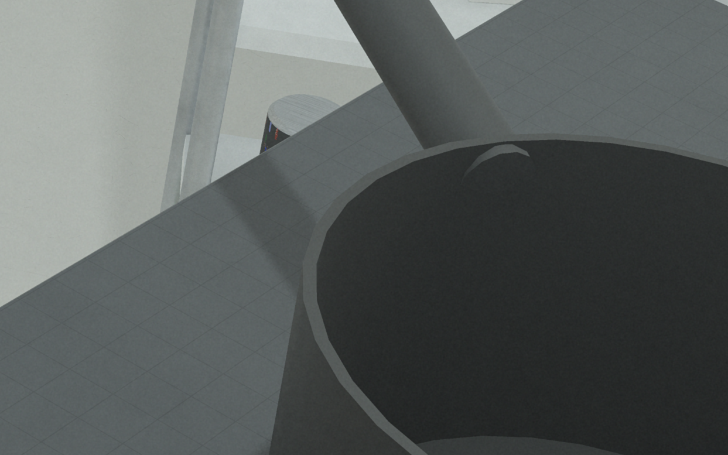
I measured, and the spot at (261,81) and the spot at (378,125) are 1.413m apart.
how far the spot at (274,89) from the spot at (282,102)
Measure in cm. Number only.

60.3

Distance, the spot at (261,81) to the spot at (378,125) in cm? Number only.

141.3

